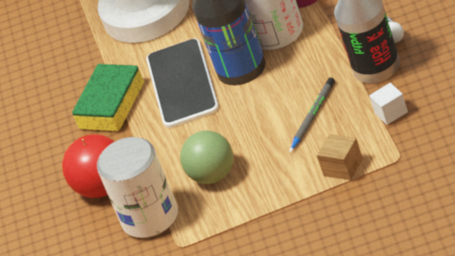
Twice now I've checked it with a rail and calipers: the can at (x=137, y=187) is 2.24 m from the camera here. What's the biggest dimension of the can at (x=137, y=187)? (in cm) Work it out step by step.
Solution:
Distance = 224.0 cm (from the question)
Edges: (117, 140), (158, 234)
Apparent size = √((158 − 117)² + (234 − 140)²) = 103 px
Focal length ≈ 2390 px
Real size = distance × apparent size / focal length = 224.0 × 103 / 2390 = 9.7 cm
